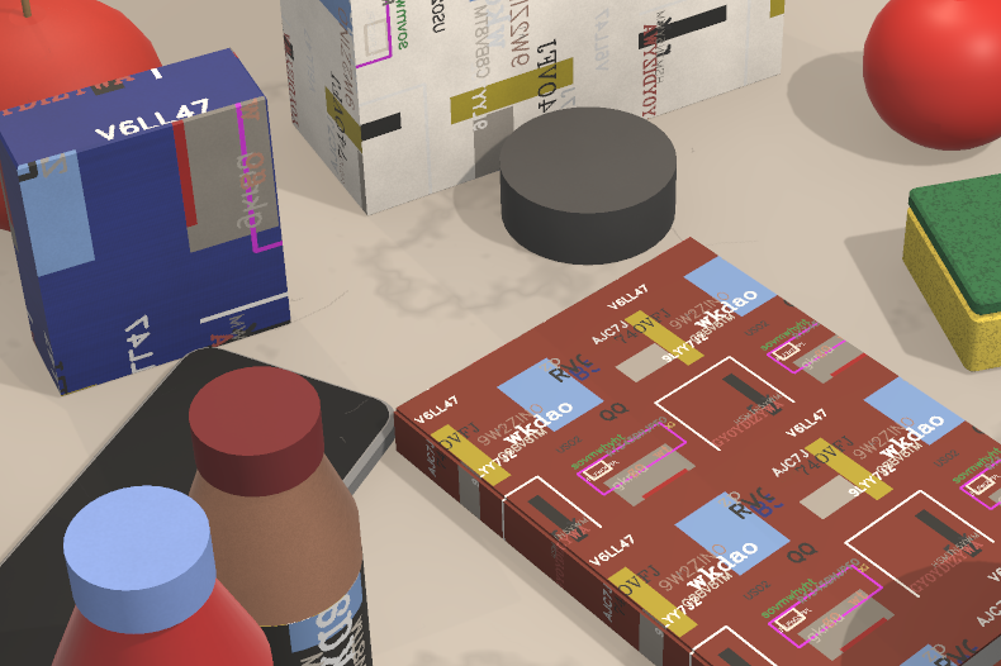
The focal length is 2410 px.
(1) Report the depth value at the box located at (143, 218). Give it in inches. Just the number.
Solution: 27.9
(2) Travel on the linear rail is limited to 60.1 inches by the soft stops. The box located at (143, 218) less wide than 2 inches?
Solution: No
